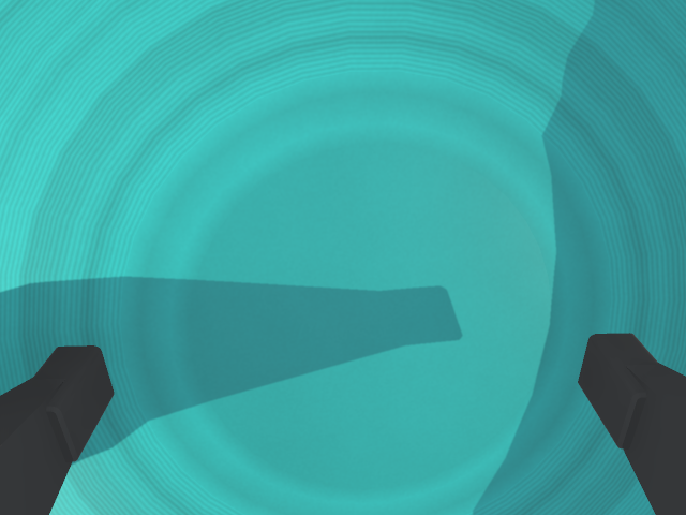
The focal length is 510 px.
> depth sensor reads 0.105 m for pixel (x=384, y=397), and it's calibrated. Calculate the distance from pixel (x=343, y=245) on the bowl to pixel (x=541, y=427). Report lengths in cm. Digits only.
6
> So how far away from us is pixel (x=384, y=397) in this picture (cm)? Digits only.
10.5
